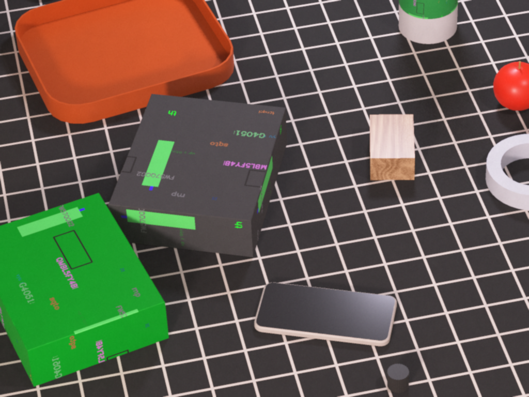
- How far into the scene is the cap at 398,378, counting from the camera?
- Around 1.98 m.
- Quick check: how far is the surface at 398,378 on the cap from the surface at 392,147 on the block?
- Around 0.35 m.
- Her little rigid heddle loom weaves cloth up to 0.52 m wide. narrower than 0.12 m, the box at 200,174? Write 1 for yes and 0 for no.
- 0
